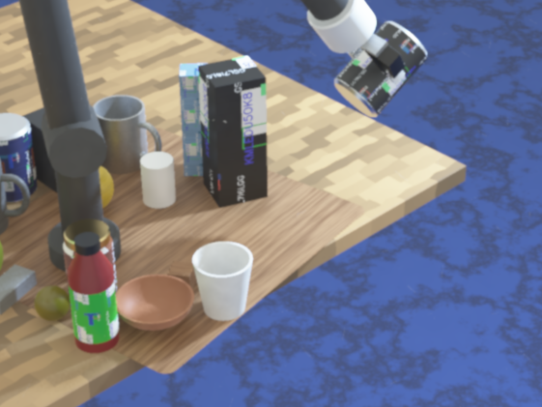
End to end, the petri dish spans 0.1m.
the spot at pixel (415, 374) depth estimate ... 3m.
